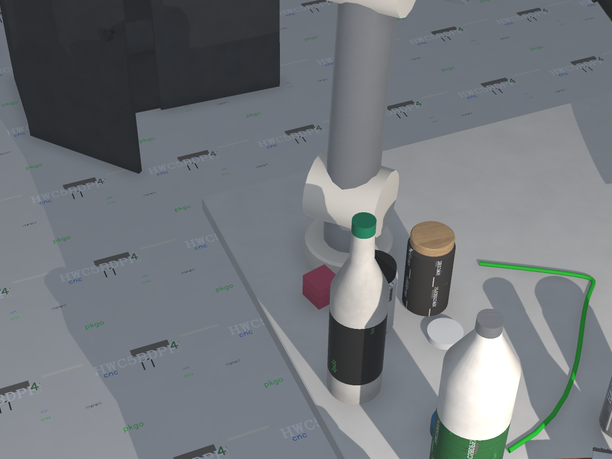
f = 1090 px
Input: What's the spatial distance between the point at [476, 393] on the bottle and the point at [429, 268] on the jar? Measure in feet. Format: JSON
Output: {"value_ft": 1.2}
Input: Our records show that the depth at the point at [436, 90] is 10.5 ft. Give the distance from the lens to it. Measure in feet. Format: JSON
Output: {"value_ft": 10.5}
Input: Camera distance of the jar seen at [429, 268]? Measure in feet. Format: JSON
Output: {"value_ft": 5}
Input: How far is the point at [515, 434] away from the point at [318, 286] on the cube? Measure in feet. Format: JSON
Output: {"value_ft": 1.2}
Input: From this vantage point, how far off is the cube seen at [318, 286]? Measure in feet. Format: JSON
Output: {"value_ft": 5.2}
